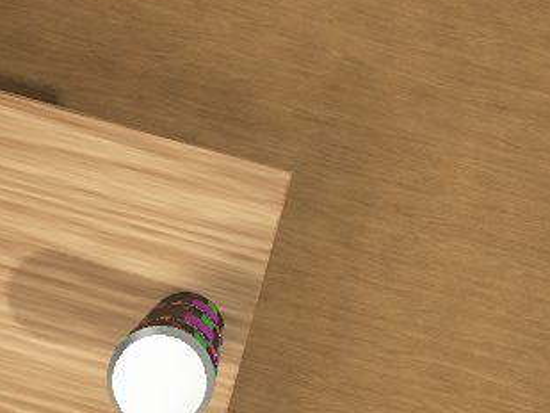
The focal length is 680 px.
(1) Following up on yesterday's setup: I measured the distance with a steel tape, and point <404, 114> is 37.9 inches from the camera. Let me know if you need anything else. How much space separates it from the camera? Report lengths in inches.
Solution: 37.9 inches
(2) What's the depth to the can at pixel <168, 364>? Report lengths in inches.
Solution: 11.2 inches
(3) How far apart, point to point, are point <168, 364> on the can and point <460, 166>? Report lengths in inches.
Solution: 29.8 inches
